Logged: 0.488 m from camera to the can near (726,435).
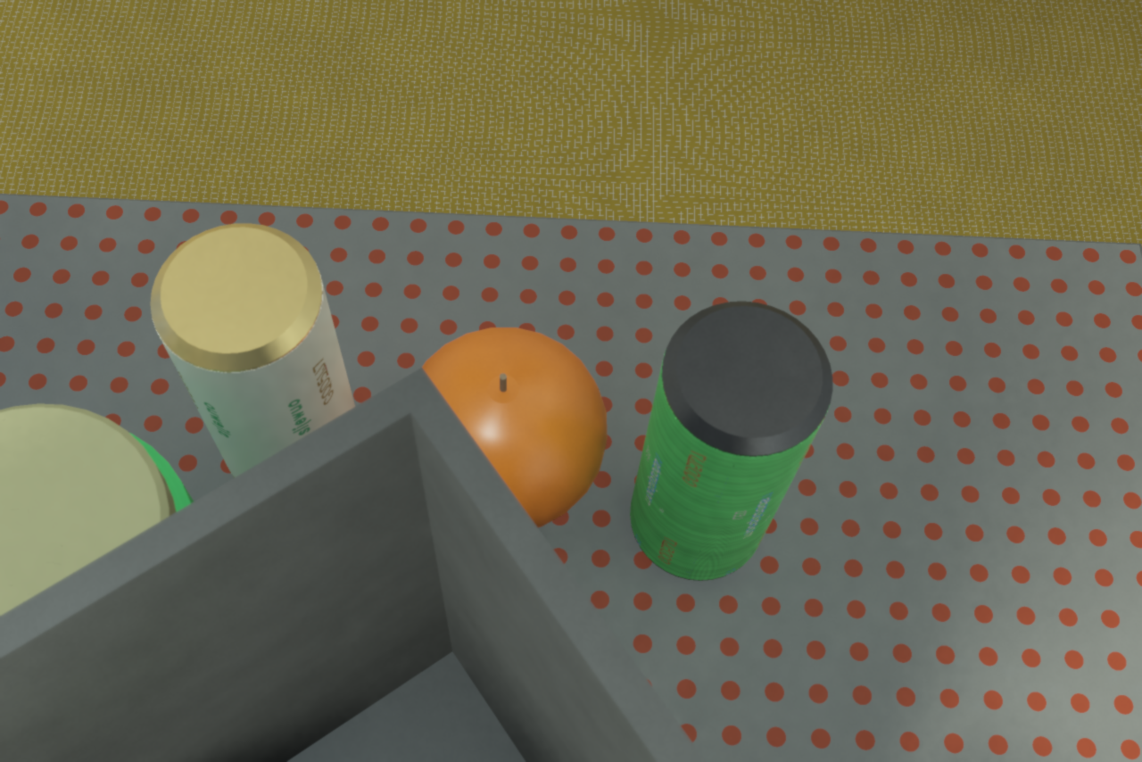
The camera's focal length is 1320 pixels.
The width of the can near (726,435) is 0.064 m.
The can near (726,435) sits 0.488 m from the camera.
